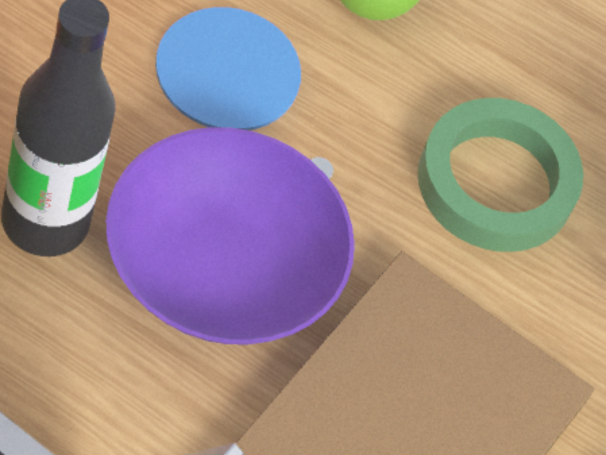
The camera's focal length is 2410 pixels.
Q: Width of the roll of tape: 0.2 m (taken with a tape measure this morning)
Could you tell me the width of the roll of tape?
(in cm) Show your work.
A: Physical size = 20.0 cm, as given
No estimate is needed, so the answer is 20.0 cm.
